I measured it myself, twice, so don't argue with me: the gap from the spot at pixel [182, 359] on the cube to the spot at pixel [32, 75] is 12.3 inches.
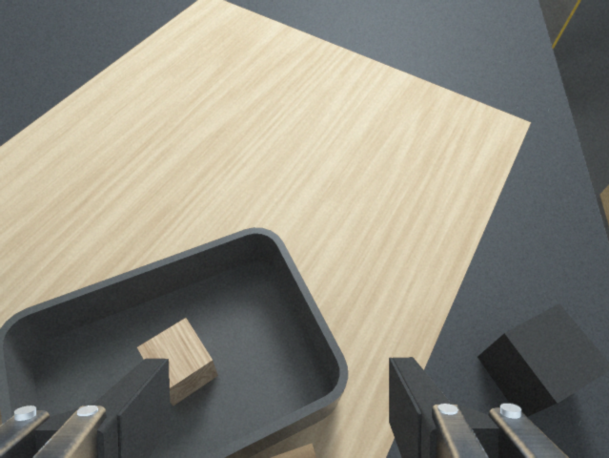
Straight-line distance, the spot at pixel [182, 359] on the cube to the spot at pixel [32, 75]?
From what you told me, 12.3 inches.
